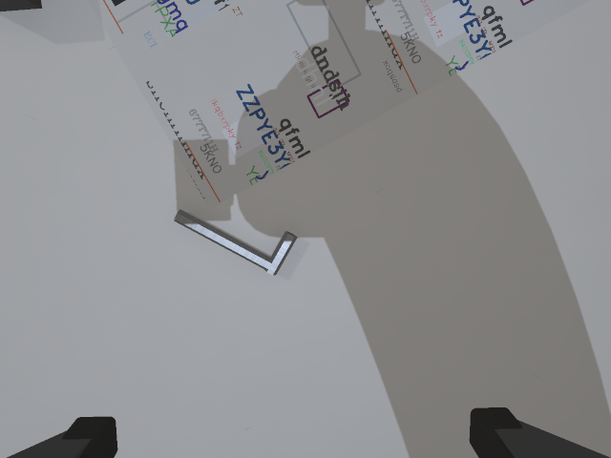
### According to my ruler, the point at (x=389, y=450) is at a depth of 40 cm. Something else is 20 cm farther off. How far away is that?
60 cm

